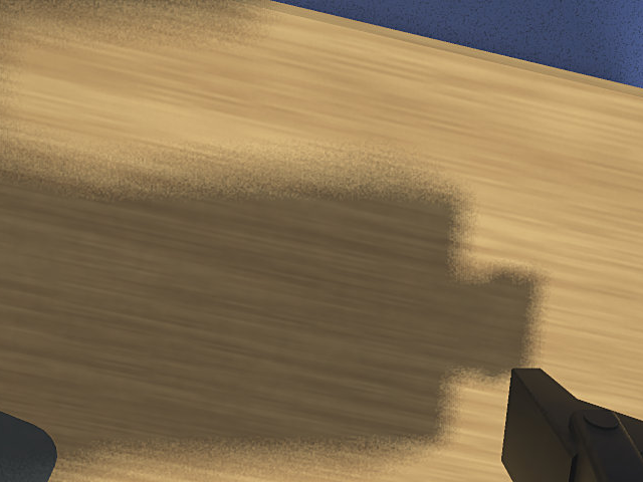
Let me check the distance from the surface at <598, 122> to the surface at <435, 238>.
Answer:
roughly 43 mm
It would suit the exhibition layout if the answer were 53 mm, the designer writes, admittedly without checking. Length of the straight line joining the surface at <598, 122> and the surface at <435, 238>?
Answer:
roughly 43 mm
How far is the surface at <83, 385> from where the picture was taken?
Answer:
roughly 147 mm
